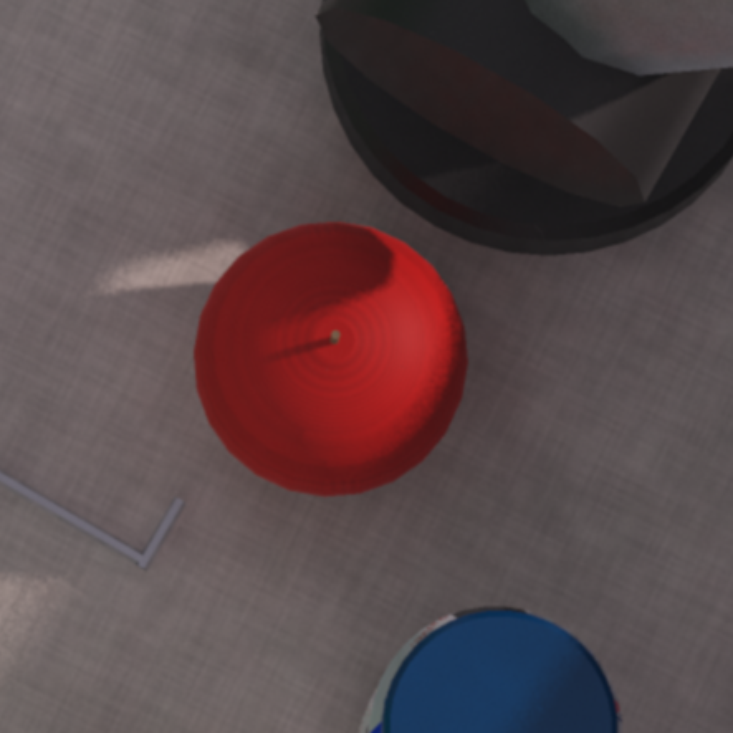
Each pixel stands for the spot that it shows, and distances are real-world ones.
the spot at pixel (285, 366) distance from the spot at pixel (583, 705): 15 cm
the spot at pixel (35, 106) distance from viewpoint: 153 cm
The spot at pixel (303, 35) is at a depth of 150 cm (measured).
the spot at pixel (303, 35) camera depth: 150 cm
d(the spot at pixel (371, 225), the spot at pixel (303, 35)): 6 cm
